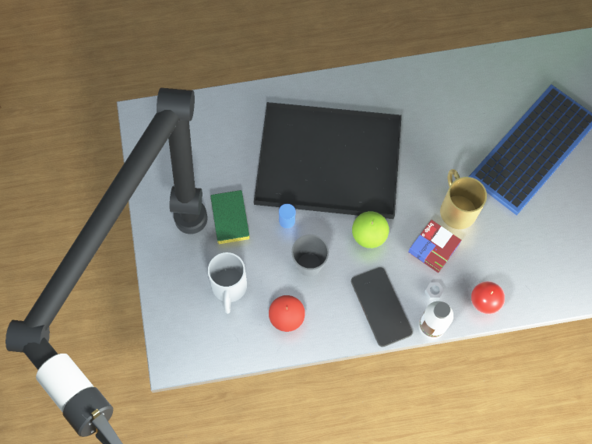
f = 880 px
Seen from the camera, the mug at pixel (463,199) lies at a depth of 6.2 ft.
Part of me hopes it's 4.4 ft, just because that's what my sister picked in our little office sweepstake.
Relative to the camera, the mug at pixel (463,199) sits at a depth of 6.2 ft.
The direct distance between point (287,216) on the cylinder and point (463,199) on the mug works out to 1.3 ft.
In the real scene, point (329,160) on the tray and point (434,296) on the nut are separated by 1.2 ft, point to point.
